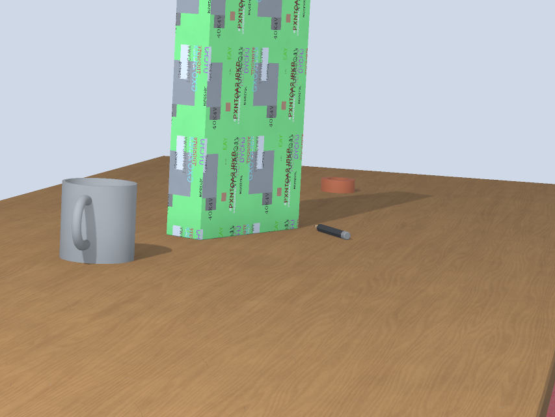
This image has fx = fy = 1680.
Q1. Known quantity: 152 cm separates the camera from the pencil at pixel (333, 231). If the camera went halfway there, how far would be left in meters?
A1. 0.76 m.

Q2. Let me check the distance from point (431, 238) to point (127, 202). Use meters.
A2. 0.35 m.

